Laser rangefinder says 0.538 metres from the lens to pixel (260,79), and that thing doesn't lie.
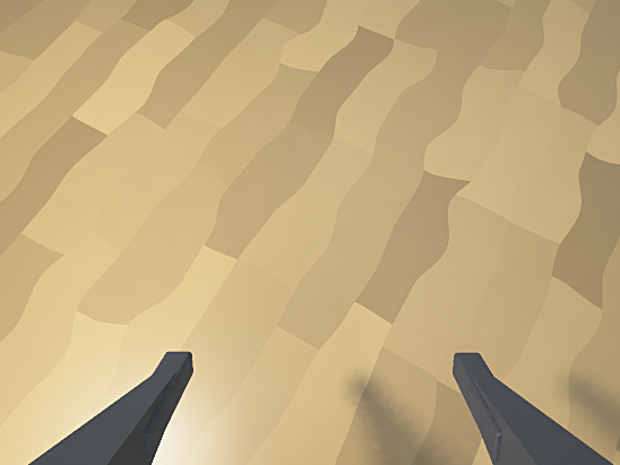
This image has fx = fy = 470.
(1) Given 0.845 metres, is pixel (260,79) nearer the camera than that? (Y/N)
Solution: Y
